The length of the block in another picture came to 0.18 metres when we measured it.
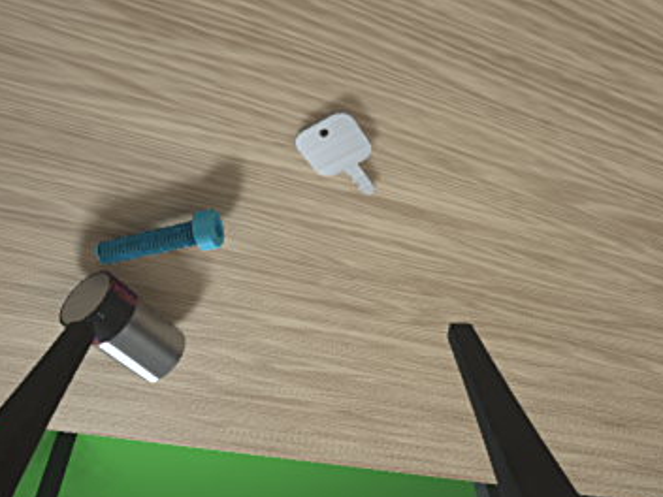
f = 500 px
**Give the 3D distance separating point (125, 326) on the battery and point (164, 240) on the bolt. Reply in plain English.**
The Euclidean distance from point (125, 326) on the battery to point (164, 240) on the bolt measures 0.056 metres.

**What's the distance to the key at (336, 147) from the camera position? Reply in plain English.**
Relative to the camera, the key at (336, 147) sits at a depth of 0.207 metres.

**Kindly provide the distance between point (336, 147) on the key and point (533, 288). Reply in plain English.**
The vector from point (336, 147) on the key to point (533, 288) has a length of 0.157 metres.

